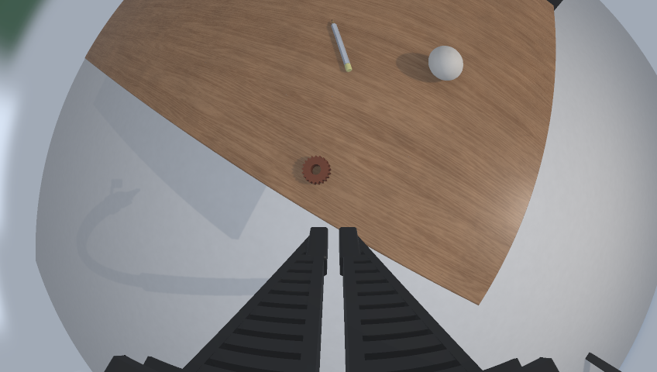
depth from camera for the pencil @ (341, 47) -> It's roughly 345 mm from the lens.
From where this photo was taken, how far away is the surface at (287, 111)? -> The depth is 355 mm.
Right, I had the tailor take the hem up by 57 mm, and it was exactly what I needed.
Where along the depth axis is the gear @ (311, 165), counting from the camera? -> It's roughly 327 mm from the lens.
